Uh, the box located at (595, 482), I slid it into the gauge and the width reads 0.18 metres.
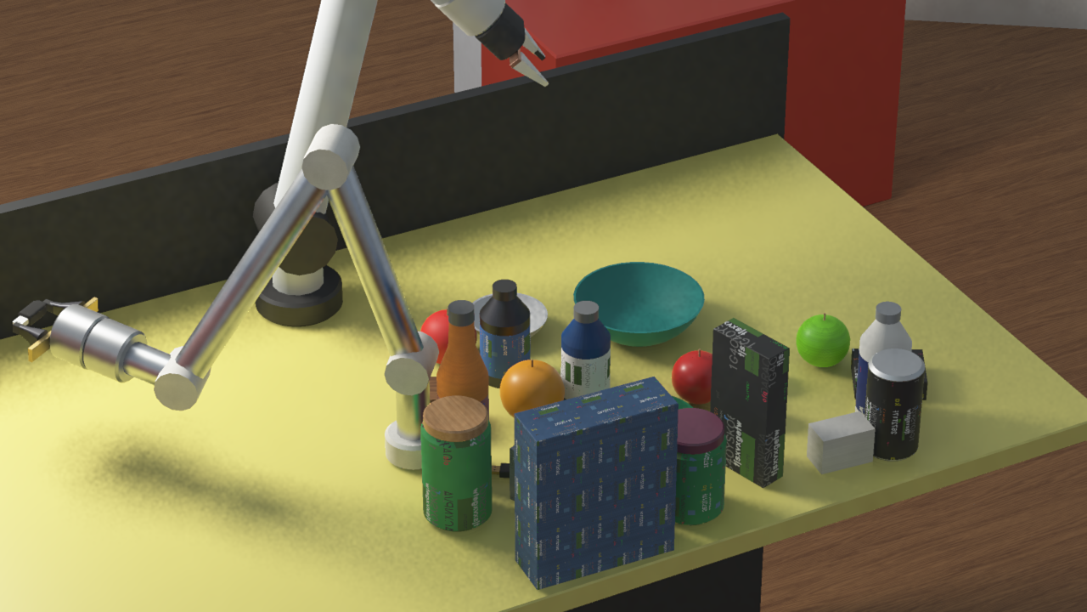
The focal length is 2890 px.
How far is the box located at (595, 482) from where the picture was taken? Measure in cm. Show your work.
Physical size ≈ 18.0 cm (as stated)
Endpoints: (515, 483), (675, 482)
Size in the image = √((675 − 515)² + (483 − 482)²) = 160 px
Depth = focal length × physical size ÷ size in the image = 2890 × 18.0 ÷ 160 = 325.1 cm
